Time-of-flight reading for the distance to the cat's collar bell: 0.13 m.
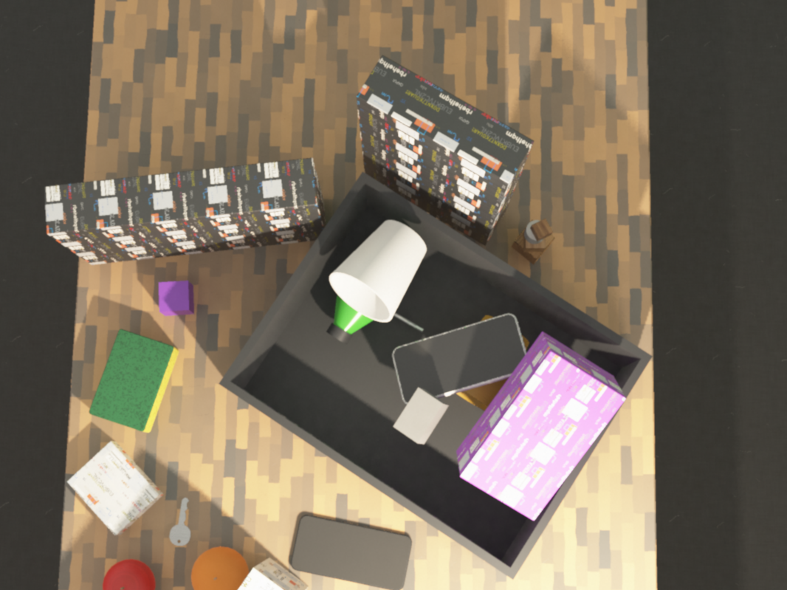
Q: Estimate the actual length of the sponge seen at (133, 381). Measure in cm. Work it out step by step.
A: Depth ≈ 139.8 cm
Endpoints: (118, 423), (149, 338)
Size in the image = √((149 − 118)² + (423 − 338)²) = 90 px
Focal length ≈ 1150 px
Actual size = depth × size in the image ÷ focal length = 139.8 × 90 ÷ 1150 = 10.9 cm
